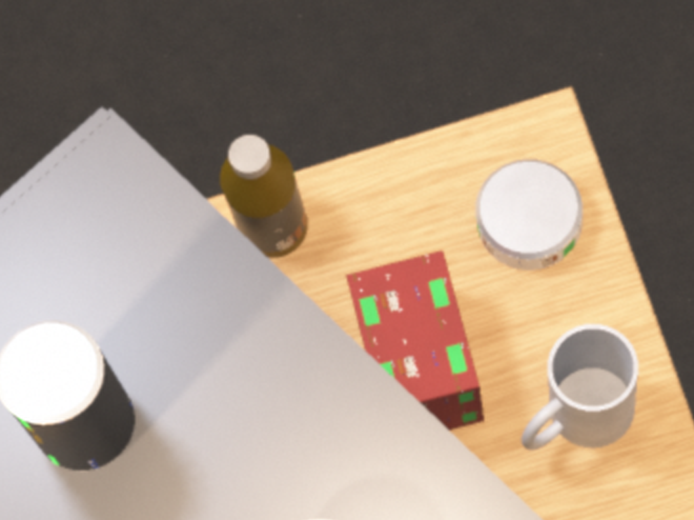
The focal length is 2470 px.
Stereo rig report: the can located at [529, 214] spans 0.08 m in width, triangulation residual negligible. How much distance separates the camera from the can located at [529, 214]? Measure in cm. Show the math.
Actual span = 8.0 cm (given)
Endpoints: (475, 214), (582, 214)
Span in the image = 582 - 475 = 107 px
Depth = focal length · actual span / span in the image = 2470 · 8.0 / 107 = 184.7 cm
